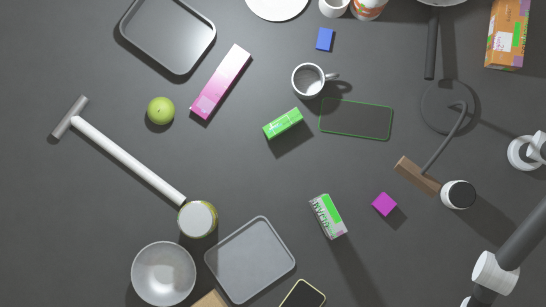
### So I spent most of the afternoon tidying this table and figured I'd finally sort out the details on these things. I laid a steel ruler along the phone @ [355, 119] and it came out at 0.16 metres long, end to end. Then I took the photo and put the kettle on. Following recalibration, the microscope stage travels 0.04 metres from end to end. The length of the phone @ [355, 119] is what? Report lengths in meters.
No need to estimate: it's 0.16 metres.

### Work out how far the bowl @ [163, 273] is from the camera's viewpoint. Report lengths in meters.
The depth is 2.04 metres.

